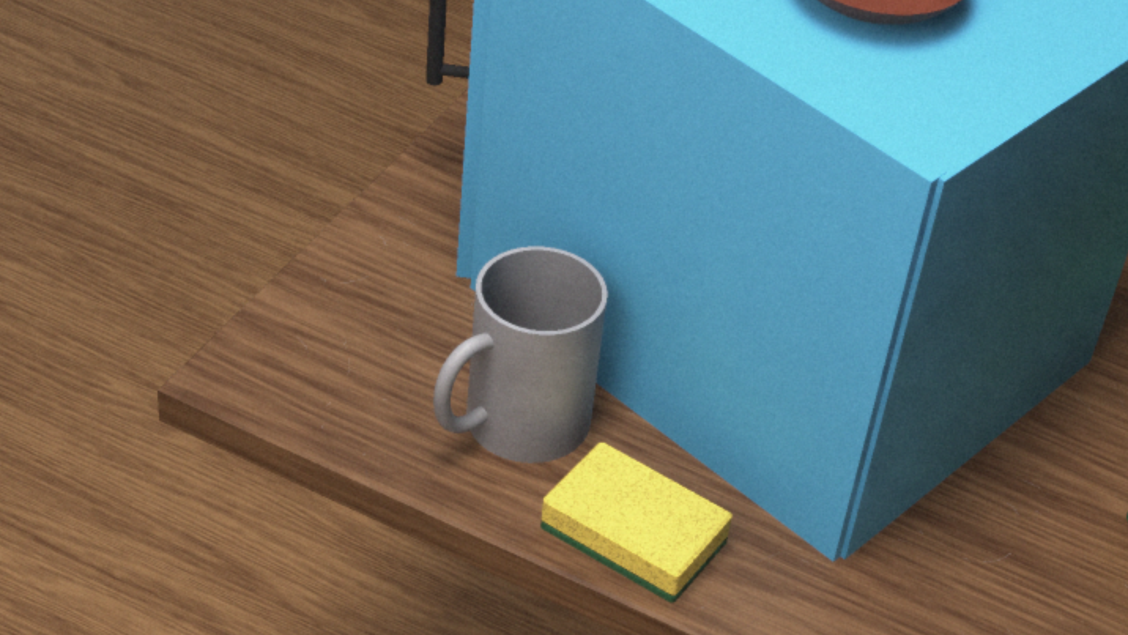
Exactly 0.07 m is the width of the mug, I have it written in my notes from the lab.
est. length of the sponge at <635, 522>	0.08 m
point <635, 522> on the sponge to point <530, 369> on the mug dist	0.09 m
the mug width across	0.07 m
